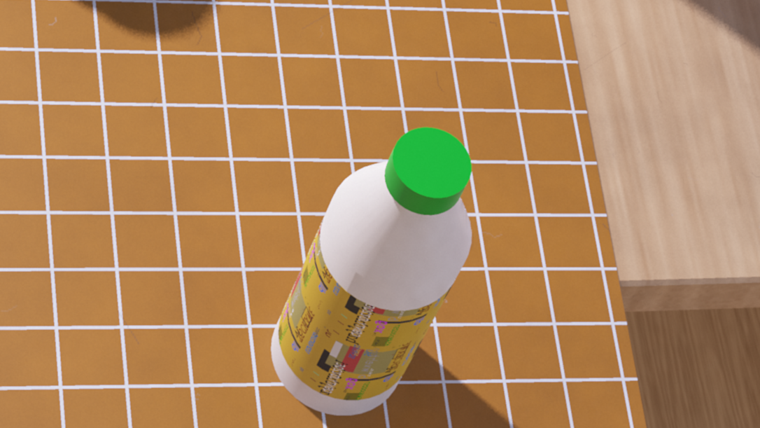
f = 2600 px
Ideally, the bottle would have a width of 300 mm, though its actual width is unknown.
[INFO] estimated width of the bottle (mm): 55
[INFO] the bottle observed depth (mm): 975
